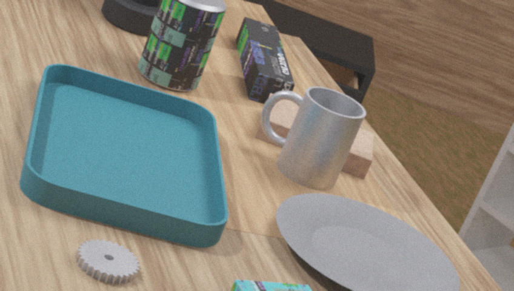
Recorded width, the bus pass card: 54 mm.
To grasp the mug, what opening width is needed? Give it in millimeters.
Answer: 105 mm
